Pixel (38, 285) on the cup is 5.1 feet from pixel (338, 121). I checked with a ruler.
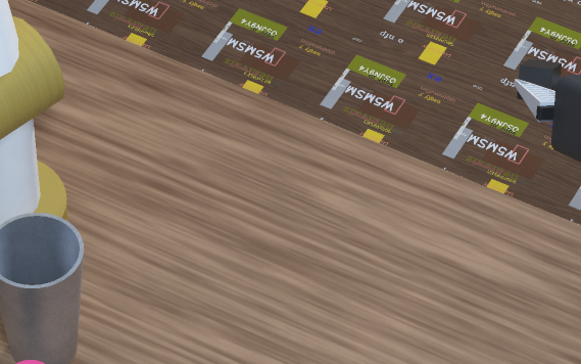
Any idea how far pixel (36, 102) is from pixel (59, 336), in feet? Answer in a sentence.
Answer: The 3D distance between pixel (36, 102) and pixel (59, 336) comes to 0.6 feet.
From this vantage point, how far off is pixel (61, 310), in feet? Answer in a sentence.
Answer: The distance between the lens and pixel (61, 310) is 6.7 feet.
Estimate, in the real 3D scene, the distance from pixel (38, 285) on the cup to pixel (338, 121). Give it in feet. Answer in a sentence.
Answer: Between pixel (38, 285) on the cup and pixel (338, 121), the distance is 5.1 feet.
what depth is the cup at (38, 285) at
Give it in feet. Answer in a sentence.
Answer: The camera is separated from the cup at (38, 285) by 6.6 feet.
